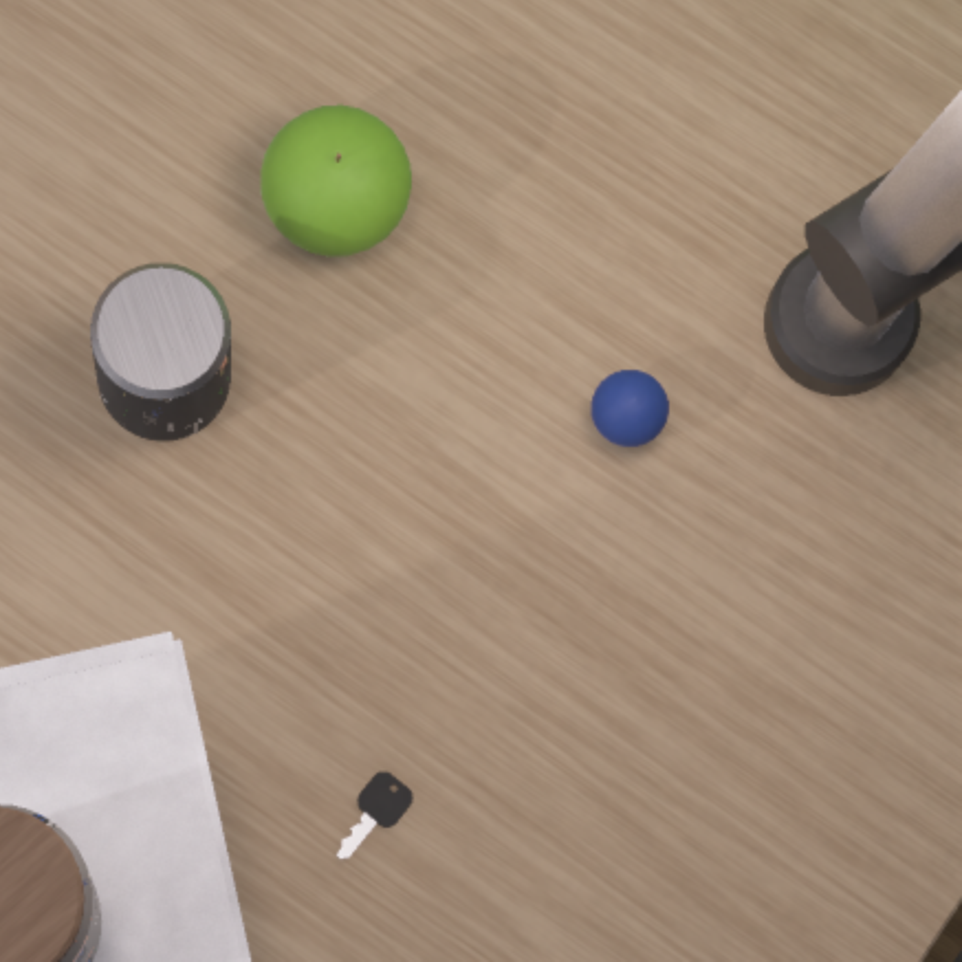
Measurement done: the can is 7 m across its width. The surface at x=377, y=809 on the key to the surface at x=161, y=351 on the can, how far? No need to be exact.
28 centimetres
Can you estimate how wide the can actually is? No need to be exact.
7 m can't be right. It looks like about 7 centimetres.
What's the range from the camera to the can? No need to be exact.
182 centimetres
